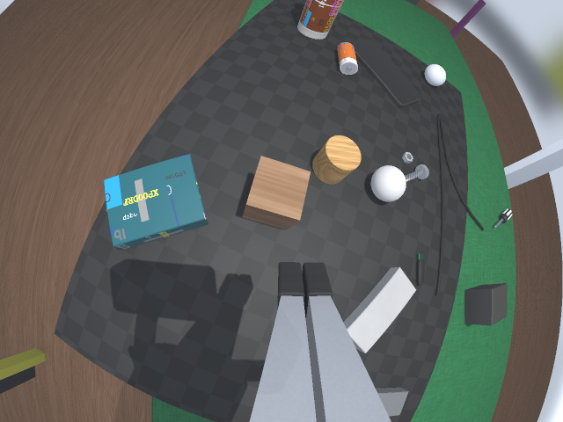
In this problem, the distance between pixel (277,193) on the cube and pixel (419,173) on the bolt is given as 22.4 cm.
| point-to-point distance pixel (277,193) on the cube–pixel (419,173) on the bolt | 22.4 cm |
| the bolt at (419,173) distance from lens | 31.2 cm |
